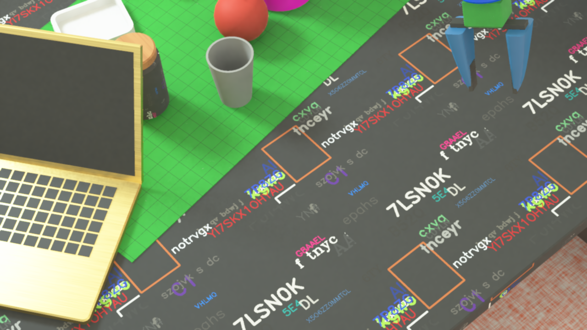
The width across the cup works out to 6 cm.
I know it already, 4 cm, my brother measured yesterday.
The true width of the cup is 4 cm.
